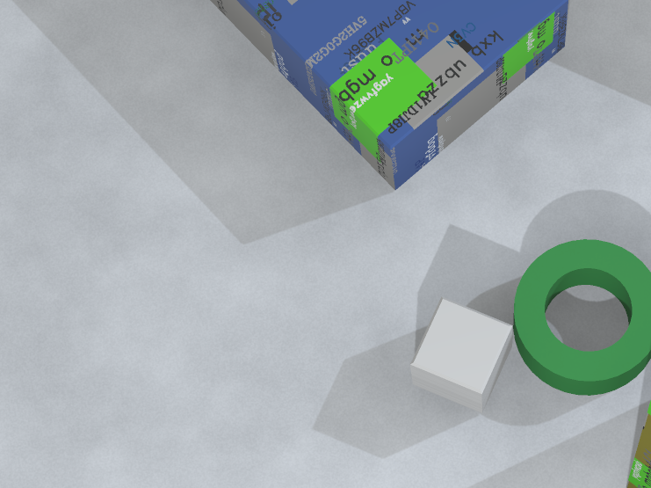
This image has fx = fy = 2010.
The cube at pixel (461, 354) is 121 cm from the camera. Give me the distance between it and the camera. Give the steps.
Depth = 121.0 cm (your figure)
Answer: 121.0 cm
